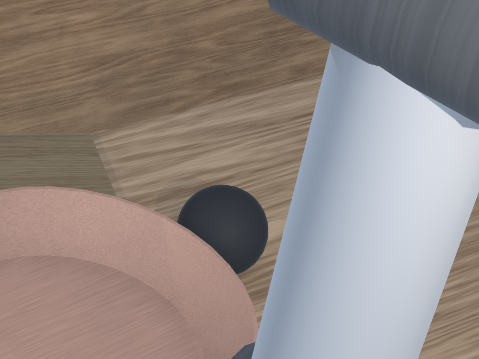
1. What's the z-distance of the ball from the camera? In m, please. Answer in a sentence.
It's 1.21 m away.
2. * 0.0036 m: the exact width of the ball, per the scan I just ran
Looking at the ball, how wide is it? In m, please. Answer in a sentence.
That 0.0036 m doesn't fit this picture. I'd estimate 0.06 m.
